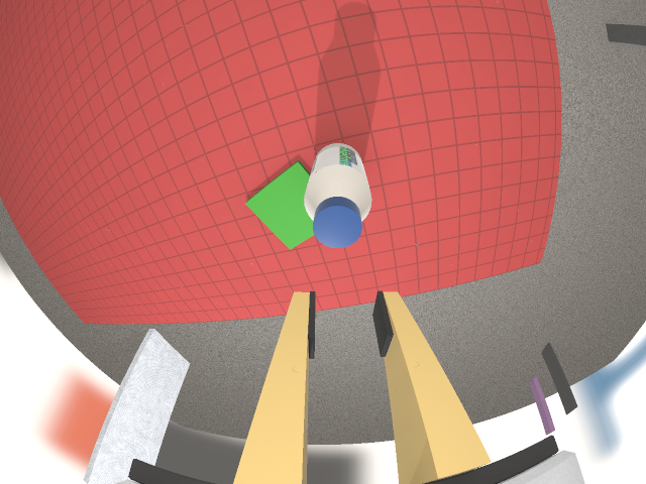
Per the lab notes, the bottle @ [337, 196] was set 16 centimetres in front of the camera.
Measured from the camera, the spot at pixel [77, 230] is 32.2 centimetres away.
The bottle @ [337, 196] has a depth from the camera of 16 centimetres.
